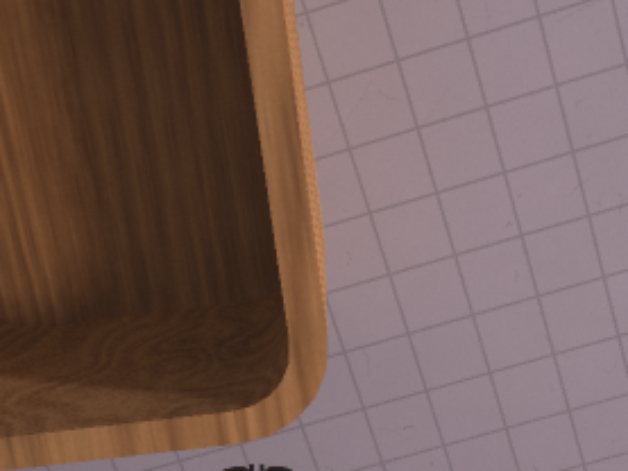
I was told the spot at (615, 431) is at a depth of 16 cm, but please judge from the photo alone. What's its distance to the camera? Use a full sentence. Seen from the camera, the spot at (615, 431) lies at a depth of 24.7 cm.
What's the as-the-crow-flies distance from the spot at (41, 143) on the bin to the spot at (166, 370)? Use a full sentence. Measured point to point, the spot at (41, 143) on the bin and the spot at (166, 370) are 5.9 cm apart.
